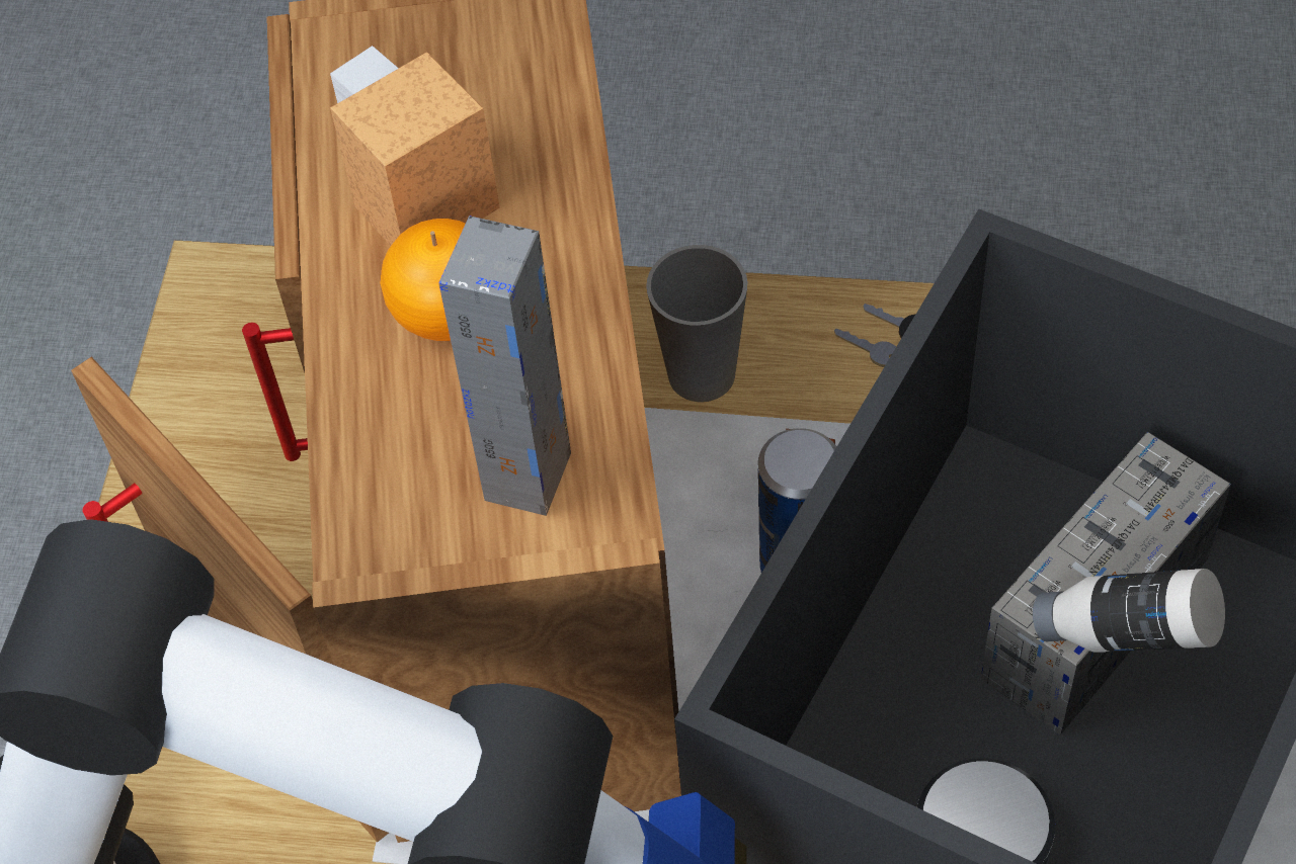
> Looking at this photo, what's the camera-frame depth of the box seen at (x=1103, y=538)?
1.41 m
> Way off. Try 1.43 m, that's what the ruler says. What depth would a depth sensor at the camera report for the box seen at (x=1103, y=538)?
1.43 m
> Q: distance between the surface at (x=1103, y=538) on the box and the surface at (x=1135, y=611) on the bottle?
0.11 m
